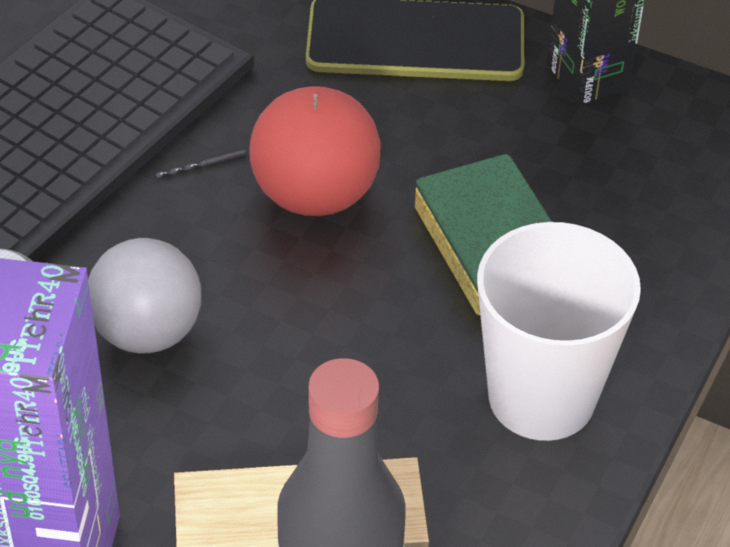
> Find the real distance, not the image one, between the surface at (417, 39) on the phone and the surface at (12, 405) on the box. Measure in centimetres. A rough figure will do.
52cm
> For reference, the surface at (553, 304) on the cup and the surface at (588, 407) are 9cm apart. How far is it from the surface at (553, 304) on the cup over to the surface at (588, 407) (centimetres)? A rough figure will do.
9cm
